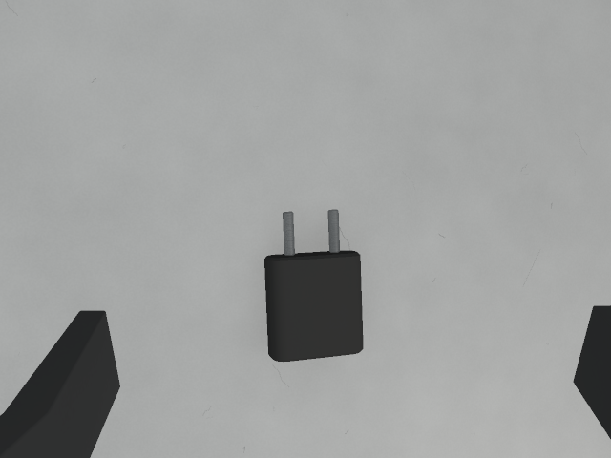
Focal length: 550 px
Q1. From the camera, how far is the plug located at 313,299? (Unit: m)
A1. 0.216 m

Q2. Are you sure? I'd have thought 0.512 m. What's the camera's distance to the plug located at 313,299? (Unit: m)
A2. 0.216 m

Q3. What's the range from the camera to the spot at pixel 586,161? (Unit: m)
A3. 0.264 m

